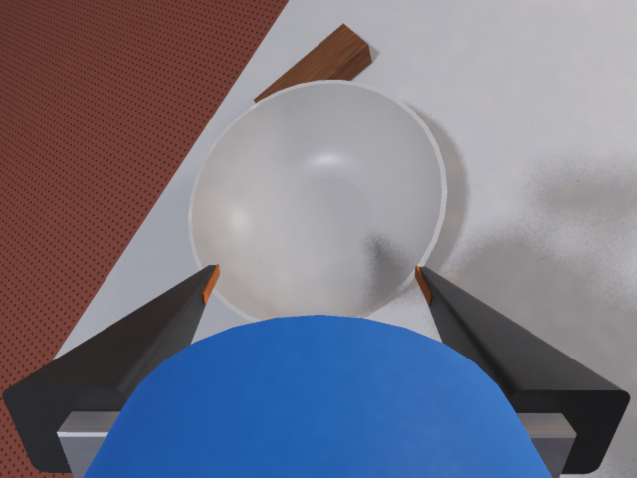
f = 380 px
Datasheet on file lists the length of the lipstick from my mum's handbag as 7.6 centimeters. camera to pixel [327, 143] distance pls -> around 30.6 centimeters
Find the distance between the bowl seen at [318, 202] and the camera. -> around 30.5 centimeters
